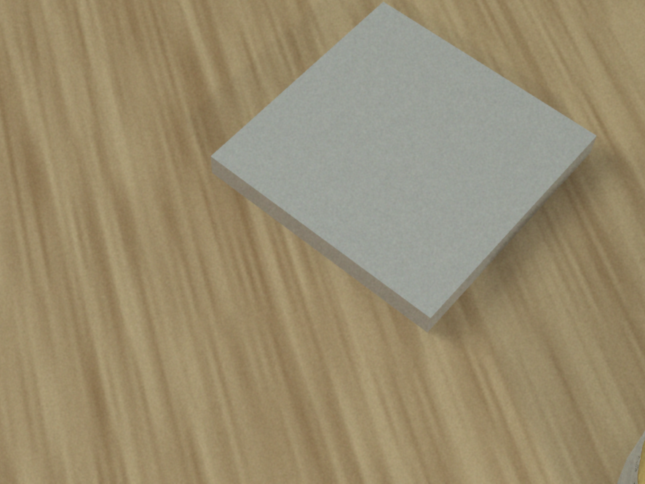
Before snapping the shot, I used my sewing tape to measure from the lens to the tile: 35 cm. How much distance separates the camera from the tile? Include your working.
Depth = 35.0 cm (given)
So the depth is 35.0 cm.
